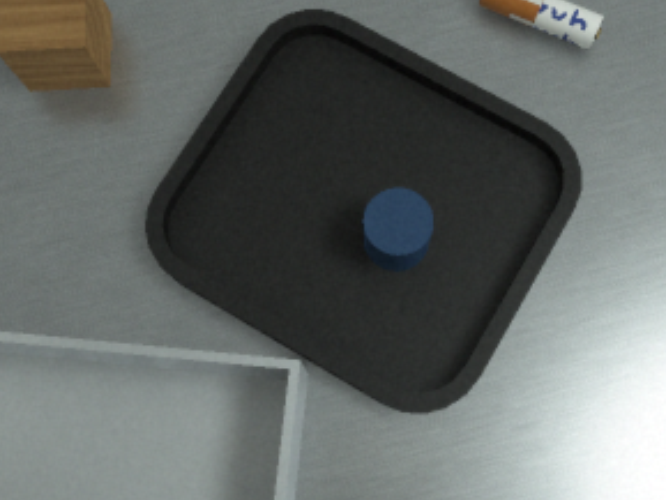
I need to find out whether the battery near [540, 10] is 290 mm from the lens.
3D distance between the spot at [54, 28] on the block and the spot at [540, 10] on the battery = 194 mm.
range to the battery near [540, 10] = 354 mm.
